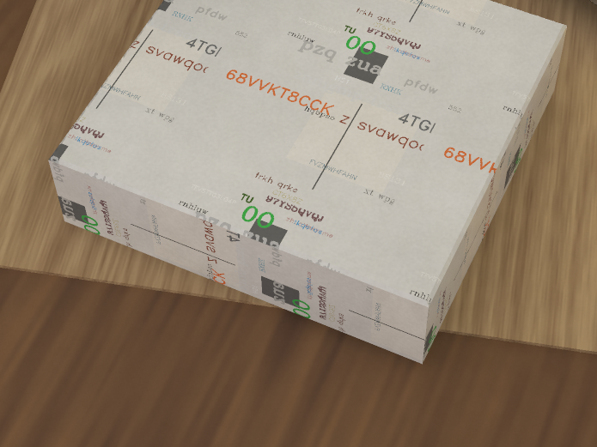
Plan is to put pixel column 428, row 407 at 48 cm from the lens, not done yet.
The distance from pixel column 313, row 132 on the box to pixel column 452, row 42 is 4 cm.
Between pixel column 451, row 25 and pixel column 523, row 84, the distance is 2 cm.
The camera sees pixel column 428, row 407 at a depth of 30 cm.
